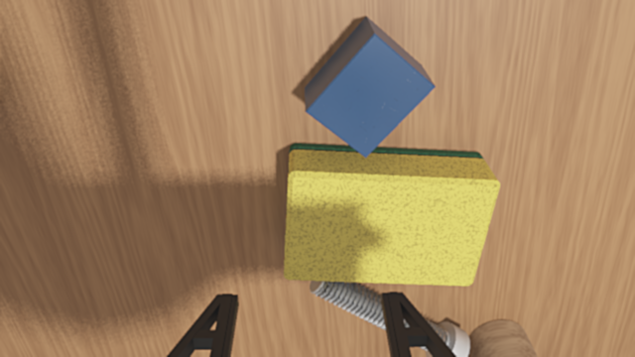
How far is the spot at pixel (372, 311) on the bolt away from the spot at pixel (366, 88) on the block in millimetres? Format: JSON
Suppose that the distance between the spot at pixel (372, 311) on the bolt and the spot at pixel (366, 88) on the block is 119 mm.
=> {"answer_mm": 119}
